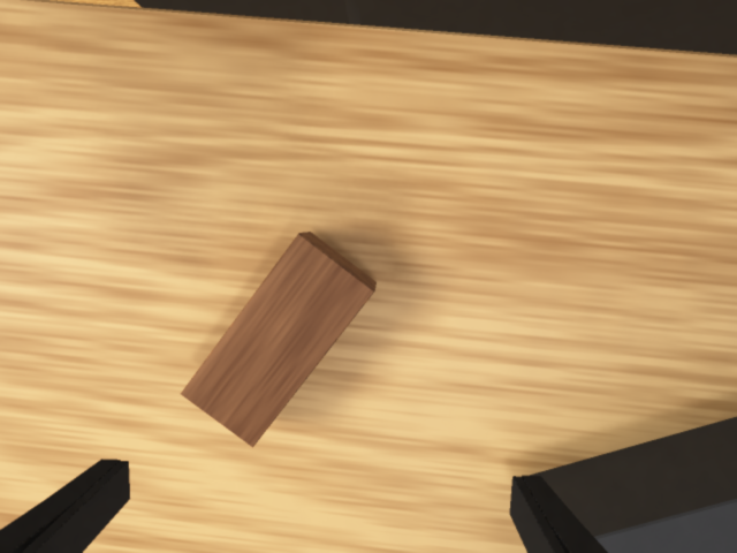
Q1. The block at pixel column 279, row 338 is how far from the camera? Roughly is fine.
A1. about 20 cm

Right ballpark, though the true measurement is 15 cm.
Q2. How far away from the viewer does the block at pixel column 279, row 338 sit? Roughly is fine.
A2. 15 cm

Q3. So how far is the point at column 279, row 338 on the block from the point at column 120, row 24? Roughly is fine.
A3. about 13 cm

